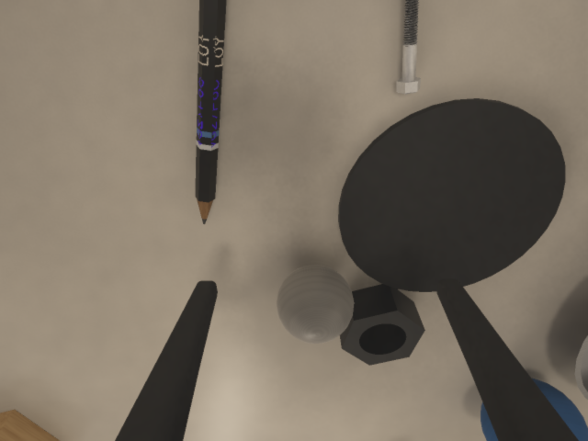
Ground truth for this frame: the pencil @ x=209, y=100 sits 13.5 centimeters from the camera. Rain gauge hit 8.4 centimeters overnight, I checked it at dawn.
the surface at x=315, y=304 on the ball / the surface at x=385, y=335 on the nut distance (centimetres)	7
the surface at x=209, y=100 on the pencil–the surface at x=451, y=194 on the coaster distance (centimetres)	11.1
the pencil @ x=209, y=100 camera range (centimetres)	13.5
